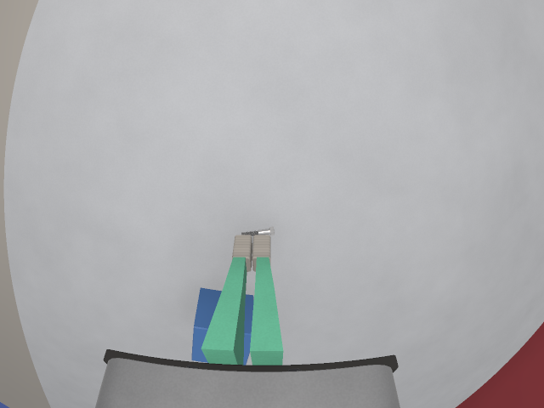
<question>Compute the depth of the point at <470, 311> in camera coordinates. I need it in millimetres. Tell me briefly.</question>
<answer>Estimated at 207 millimetres.</answer>
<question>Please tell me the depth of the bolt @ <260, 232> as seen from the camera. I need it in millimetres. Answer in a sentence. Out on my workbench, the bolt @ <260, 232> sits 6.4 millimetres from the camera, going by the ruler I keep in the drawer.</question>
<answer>I think there's been a mix-up: it looks like 147 millimetres, not 6.4 millimetres.</answer>
